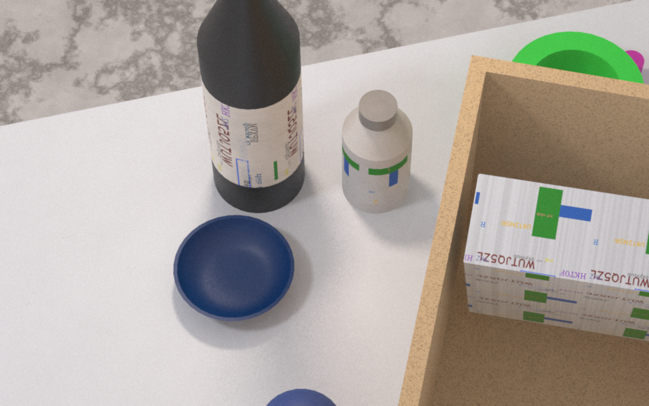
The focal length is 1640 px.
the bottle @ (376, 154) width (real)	0.05 meters.
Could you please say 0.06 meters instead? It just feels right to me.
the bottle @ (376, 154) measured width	0.05 meters.
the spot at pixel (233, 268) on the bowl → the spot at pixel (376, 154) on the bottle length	0.15 meters.
